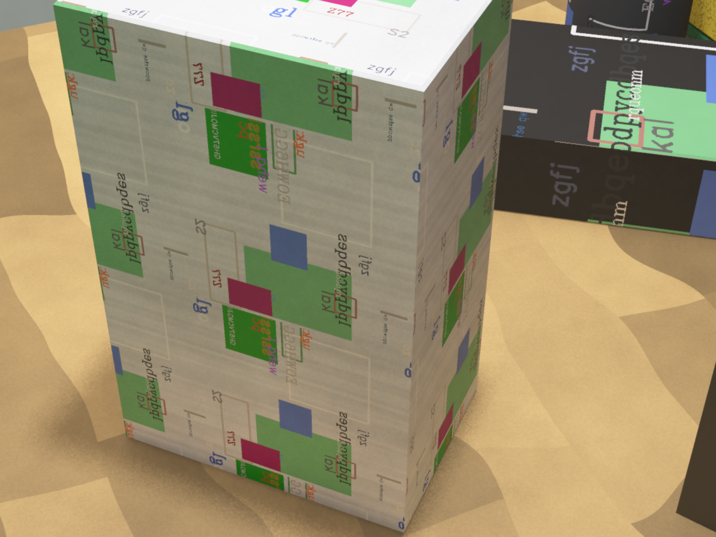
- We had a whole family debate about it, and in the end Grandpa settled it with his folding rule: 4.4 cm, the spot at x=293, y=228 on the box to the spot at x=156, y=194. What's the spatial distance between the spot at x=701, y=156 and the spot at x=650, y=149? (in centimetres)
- 2.1 cm
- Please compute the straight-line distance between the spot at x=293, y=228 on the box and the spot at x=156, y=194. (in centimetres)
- 4.4 cm
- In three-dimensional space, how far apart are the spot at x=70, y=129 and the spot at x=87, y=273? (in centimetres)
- 10.9 cm
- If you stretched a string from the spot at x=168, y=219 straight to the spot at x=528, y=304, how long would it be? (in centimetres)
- 18.5 cm
